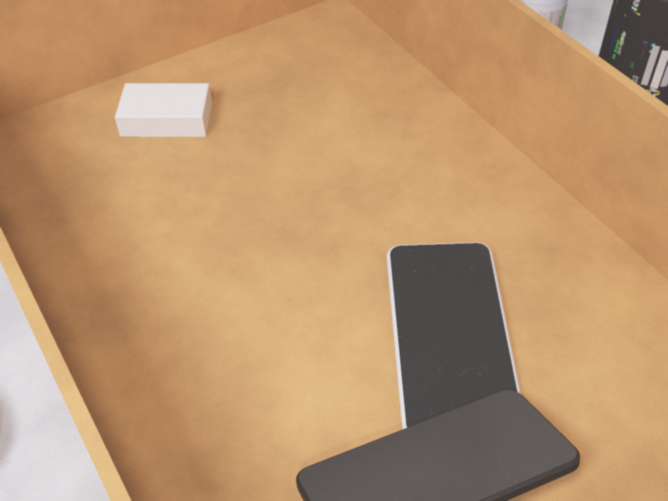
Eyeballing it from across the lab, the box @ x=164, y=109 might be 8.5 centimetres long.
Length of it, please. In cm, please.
7.6 centimeters
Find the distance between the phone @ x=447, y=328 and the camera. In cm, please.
54.8 centimeters
